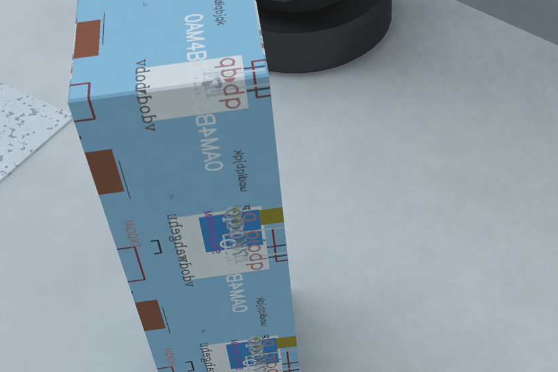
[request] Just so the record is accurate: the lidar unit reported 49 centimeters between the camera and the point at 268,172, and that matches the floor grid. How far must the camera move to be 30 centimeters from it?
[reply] That would be 19 centimeters.
